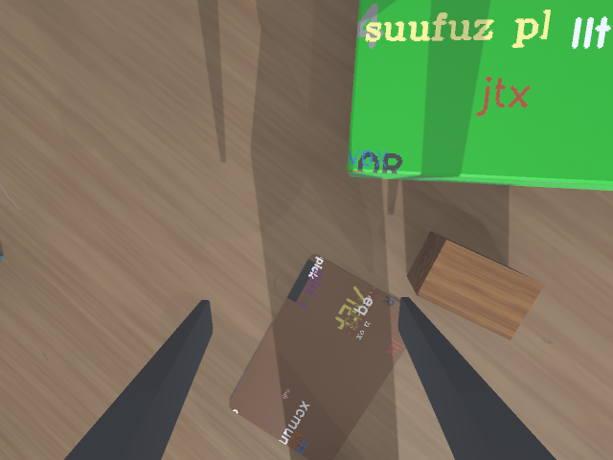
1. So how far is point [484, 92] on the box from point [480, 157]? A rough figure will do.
2cm
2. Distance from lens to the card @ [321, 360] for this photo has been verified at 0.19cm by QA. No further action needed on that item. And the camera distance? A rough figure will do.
That 0.19cm doesn't fit this picture. I'd estimate 14cm.
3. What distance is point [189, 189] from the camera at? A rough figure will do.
15cm
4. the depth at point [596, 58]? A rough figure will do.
8cm
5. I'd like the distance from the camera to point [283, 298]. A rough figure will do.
14cm
